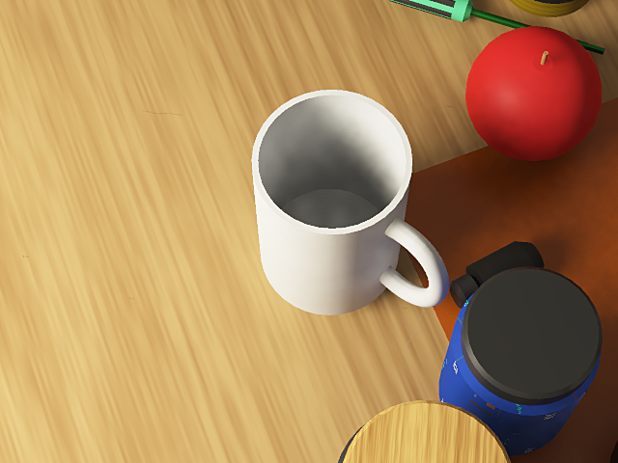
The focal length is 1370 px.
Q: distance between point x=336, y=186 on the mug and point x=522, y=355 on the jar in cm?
18.1 cm
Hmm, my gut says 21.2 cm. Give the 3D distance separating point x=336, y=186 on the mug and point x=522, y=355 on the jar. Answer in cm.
18.1 cm
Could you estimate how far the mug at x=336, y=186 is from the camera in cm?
75.6 cm
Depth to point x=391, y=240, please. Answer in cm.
67.6 cm
